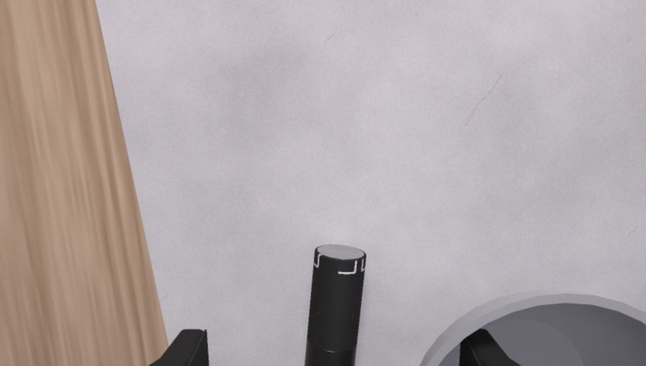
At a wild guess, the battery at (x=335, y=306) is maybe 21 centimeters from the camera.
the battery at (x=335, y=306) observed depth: 17.2 centimeters
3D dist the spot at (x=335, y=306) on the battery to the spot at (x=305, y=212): 3.5 centimeters
